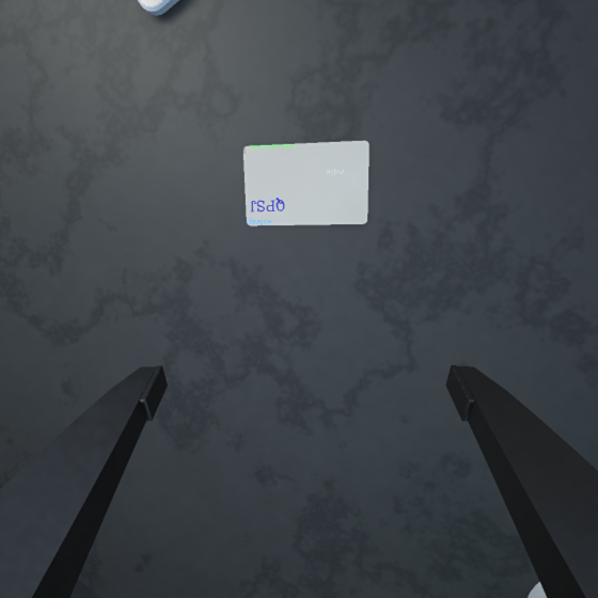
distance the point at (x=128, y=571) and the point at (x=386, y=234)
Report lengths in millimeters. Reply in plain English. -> Somewhere around 399 mm.
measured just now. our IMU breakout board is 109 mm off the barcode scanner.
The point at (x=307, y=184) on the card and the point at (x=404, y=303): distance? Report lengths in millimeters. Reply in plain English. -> That's roughly 109 mm.
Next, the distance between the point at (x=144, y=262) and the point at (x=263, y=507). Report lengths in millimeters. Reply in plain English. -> About 231 mm apart.
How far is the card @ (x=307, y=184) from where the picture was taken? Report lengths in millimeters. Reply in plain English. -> 254 mm, roughly.
